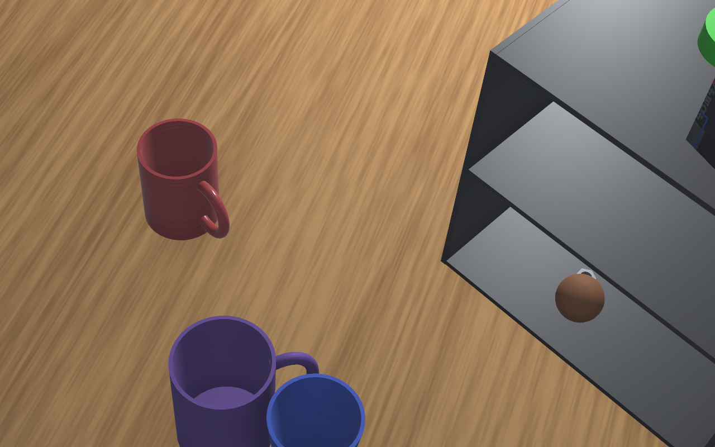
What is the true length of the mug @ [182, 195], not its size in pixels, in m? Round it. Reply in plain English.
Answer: I make the mug @ [182, 195] about 0.11 metres.
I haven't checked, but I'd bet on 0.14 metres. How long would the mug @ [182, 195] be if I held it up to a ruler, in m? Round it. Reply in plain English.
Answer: About 0.11 metres.
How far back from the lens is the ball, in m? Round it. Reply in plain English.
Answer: Looks like 0.97 metres.
